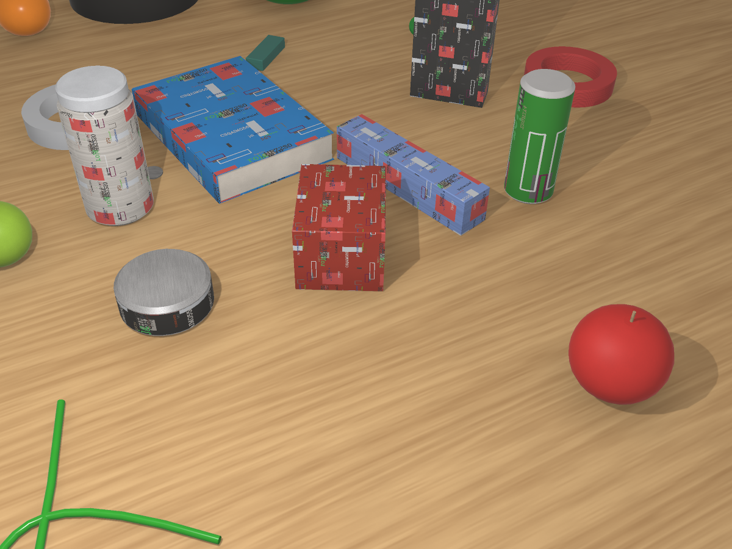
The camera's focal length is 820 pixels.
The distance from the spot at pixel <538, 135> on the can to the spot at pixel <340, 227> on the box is 232mm.
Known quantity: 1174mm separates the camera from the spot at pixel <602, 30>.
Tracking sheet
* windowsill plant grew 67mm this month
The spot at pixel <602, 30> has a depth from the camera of 1174mm.
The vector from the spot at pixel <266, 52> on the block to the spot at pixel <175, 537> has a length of 692mm.
